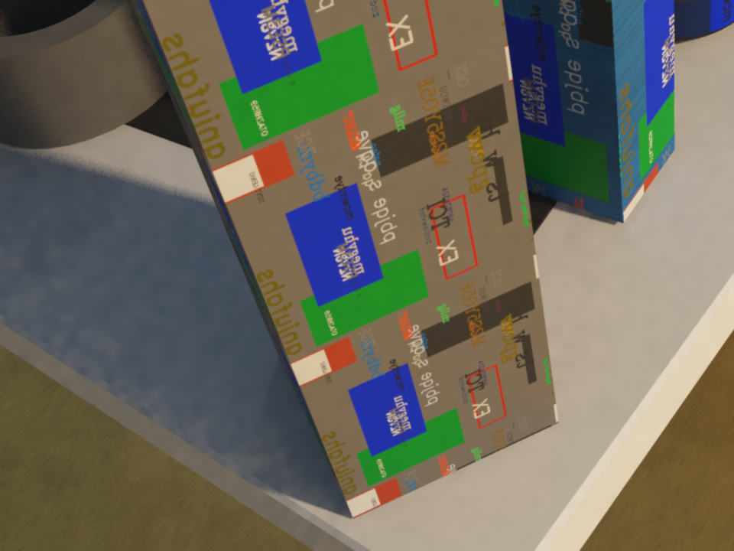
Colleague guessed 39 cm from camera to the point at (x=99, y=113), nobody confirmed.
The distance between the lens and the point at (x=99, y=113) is 49.6 cm.
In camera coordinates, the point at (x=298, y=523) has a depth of 38 cm.
